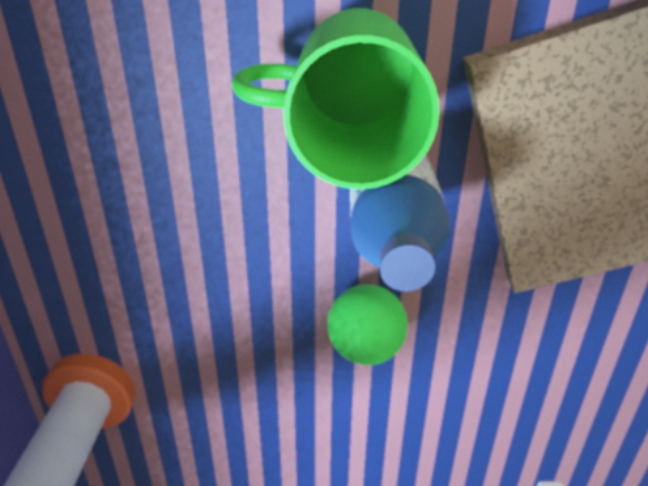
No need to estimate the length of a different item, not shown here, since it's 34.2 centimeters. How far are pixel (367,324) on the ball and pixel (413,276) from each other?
around 13.7 centimeters
